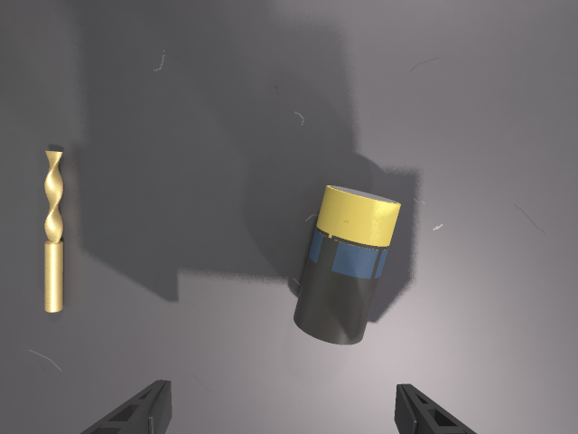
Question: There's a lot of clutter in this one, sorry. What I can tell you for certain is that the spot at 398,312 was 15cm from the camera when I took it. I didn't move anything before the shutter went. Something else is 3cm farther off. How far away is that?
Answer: It works out to 18cm.

